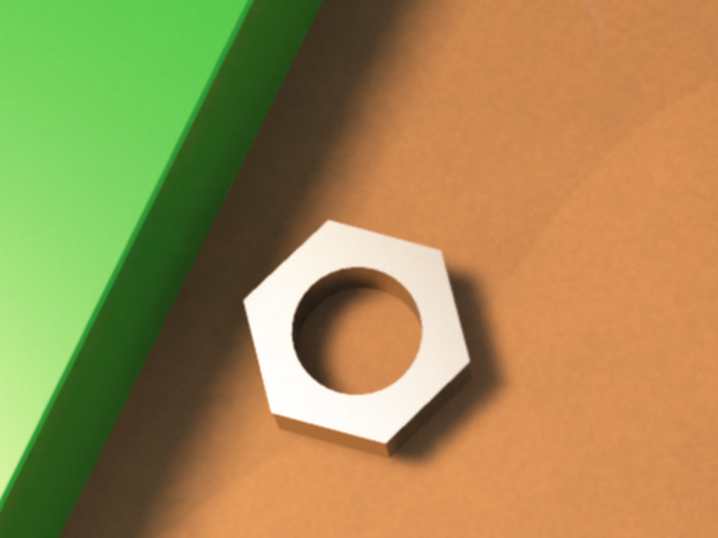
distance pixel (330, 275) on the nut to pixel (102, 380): 1 inch
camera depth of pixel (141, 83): 13 inches
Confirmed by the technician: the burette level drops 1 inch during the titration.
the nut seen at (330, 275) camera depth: 14 inches
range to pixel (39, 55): 13 inches
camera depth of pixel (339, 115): 14 inches
